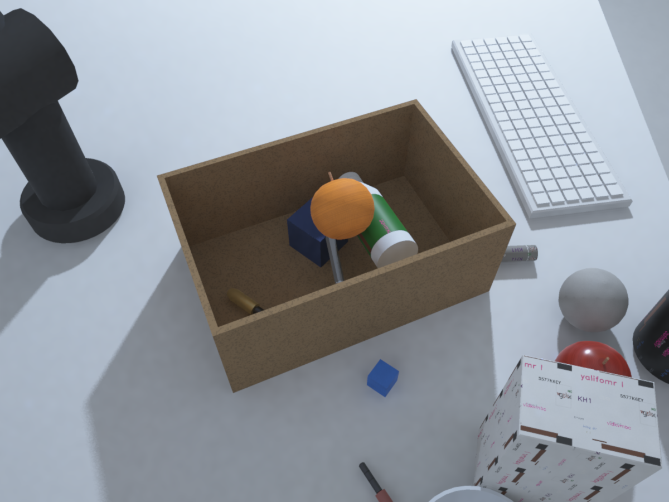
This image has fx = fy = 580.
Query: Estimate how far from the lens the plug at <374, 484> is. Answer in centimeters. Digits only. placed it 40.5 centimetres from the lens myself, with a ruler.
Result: 40.5
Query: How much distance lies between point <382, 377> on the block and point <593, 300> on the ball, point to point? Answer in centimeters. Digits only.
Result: 17.4
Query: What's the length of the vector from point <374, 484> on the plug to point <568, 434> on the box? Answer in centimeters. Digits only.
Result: 15.4
